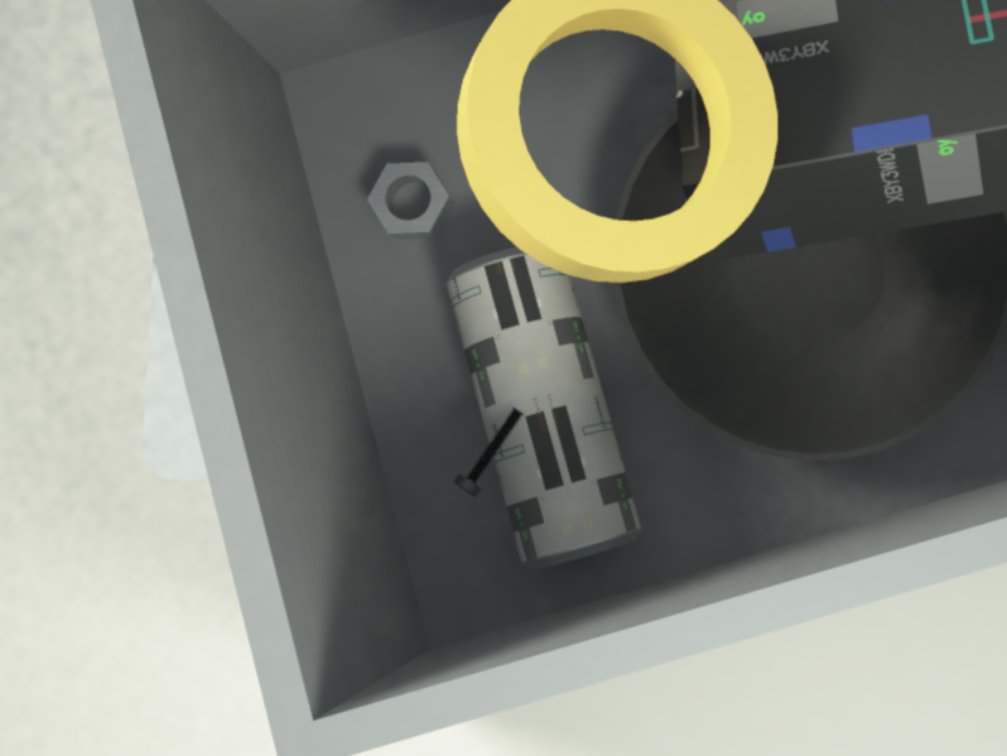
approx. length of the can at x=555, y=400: 0.13 m.
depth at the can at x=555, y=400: 0.67 m.
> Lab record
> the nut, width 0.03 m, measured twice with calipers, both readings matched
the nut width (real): 0.03 m.
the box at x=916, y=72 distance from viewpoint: 0.55 m.
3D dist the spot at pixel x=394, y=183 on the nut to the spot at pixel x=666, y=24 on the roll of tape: 0.19 m.
